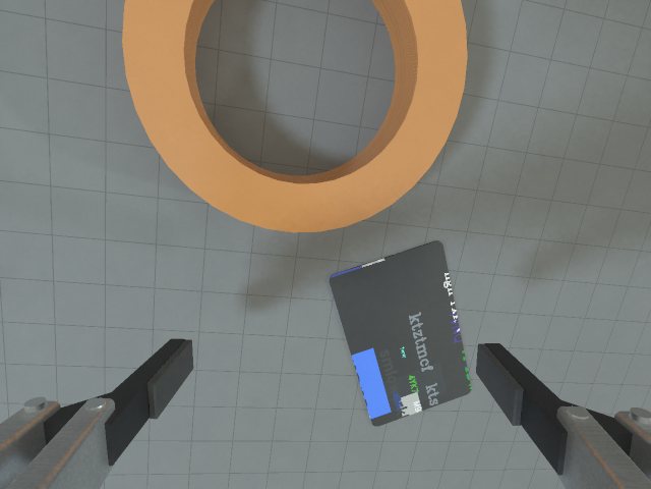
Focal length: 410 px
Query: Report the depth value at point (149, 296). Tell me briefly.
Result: Roughly 16.9 centimetres.
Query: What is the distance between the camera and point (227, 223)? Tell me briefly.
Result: I'd say 16.5 centimetres.
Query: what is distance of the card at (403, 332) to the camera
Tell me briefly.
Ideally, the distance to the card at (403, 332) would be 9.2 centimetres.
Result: Maybe 19.2 centimetres.
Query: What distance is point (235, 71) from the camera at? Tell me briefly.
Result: I'd say 15 centimetres.
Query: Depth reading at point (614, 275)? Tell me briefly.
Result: Approximately 20.3 centimetres.
